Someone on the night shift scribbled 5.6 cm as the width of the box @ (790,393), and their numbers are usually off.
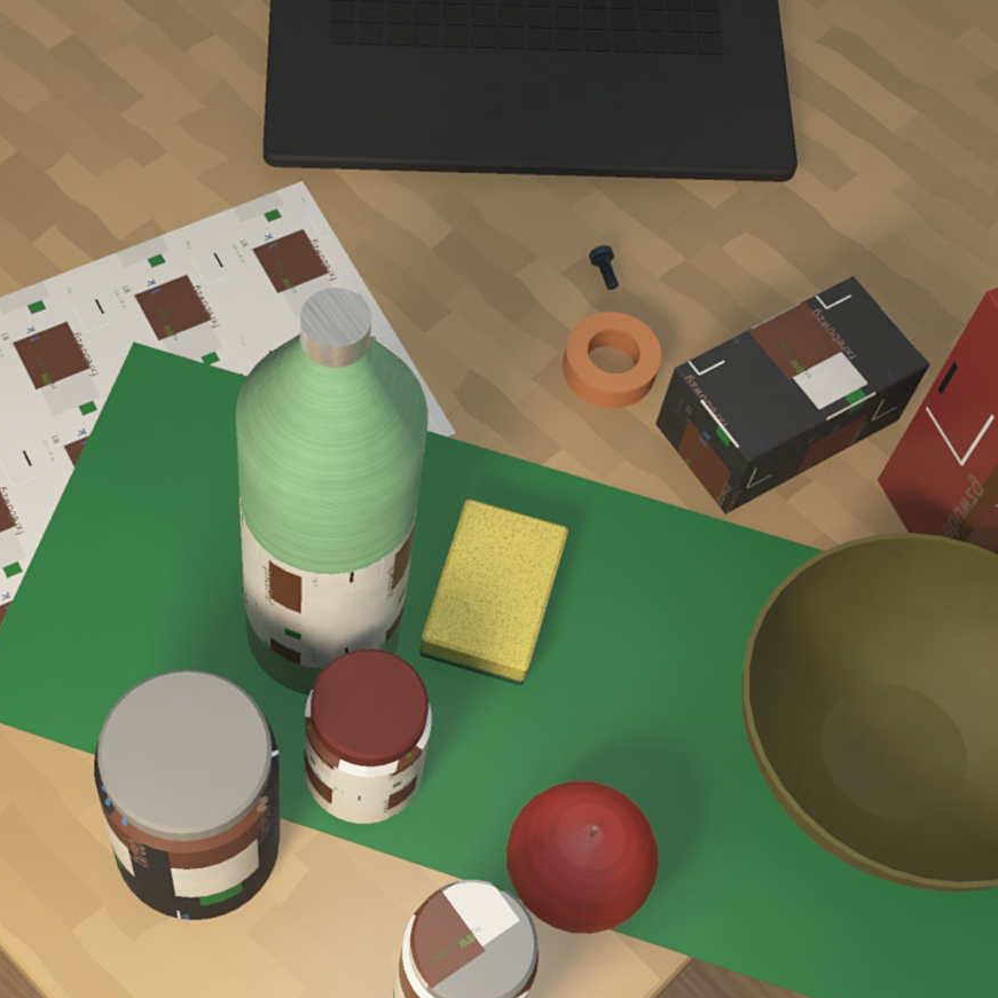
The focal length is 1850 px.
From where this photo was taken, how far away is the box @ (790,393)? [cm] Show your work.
Real span ≈ 9.0 cm
Edges: (755, 326), (827, 458)
Span in the image = √((827 - 755)² + (458 - 326)²) = 150 px
Distance from the camera = focal length × real span / span in the image = 1850 × 9.0 / 150 = 111.0 cm
